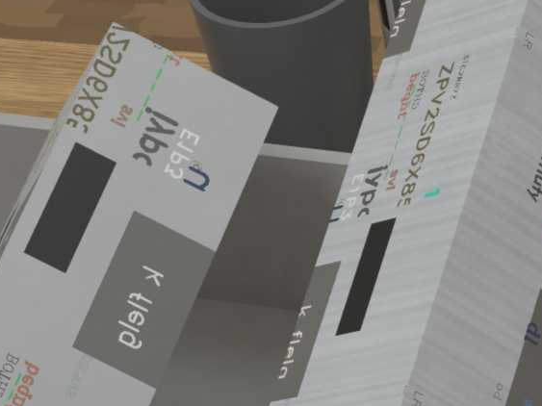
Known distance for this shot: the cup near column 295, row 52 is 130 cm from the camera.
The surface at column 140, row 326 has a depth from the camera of 116.6 cm.
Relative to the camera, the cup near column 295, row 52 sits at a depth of 130 cm.
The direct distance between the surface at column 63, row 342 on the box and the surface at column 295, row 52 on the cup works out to 19 cm.
